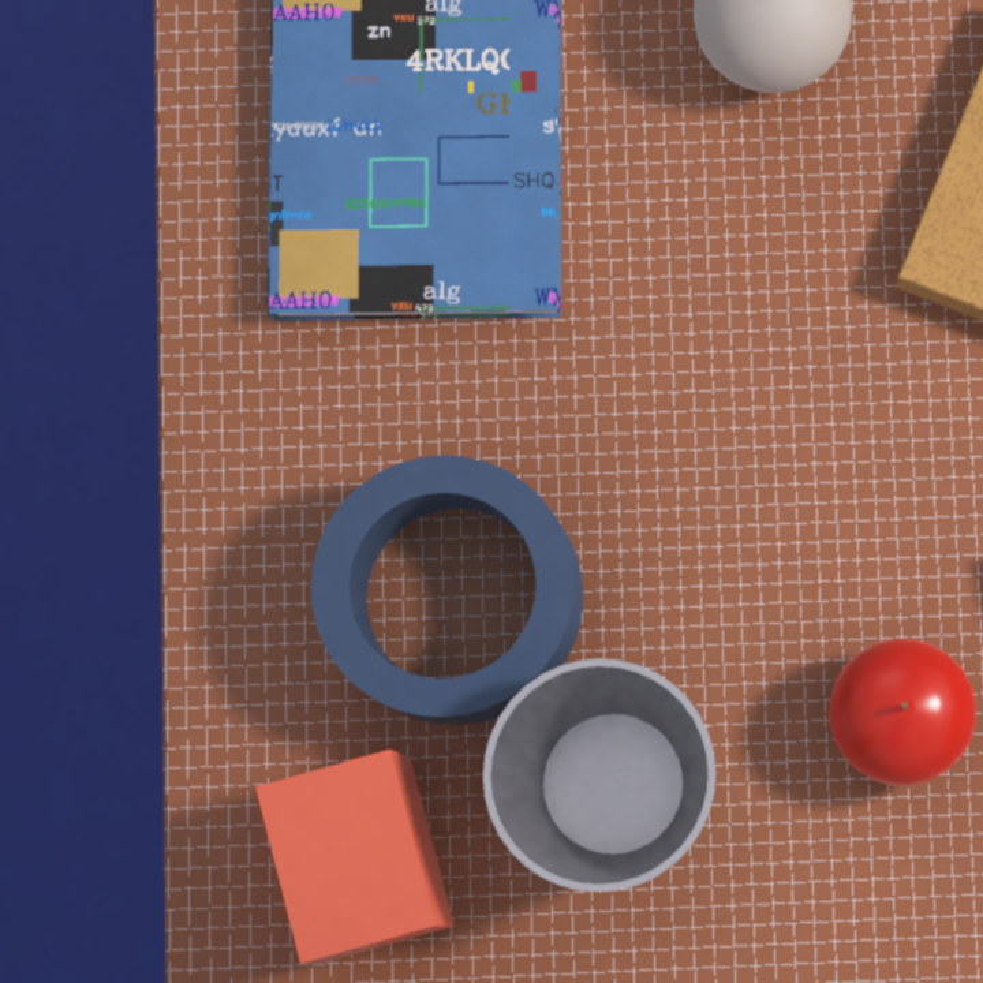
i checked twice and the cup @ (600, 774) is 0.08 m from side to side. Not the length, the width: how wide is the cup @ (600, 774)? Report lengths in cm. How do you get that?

Physical size ≈ 8.0 cm (from the question)
There's nothing to calculate: the width is 8.0 cm.
